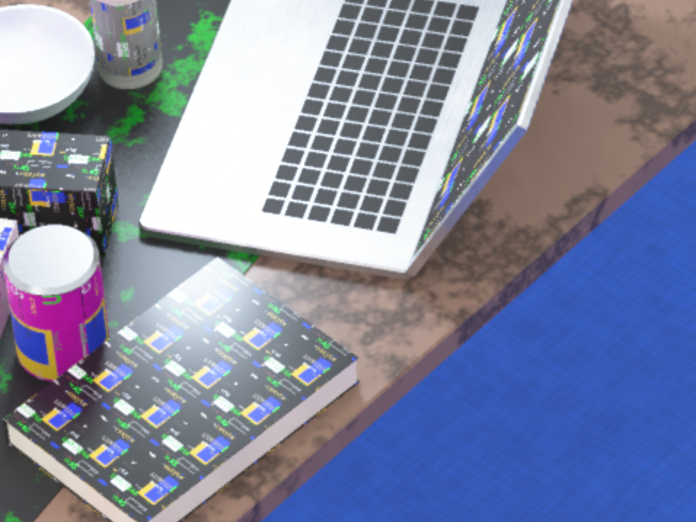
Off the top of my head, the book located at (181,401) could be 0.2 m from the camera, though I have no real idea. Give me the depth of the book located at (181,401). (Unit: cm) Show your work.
True size ~ 23.5 cm
Edge pixels: (67, 489), (294, 312)
Size in pixels = sqrt((294 - 67)**2 + (489 - 312)**2) = 288 px
Focal length ~ 4360 px
Distance from the camera = focal length * true size / size in pixels = 4360 * 23.5 / 288 = 355.8 cm
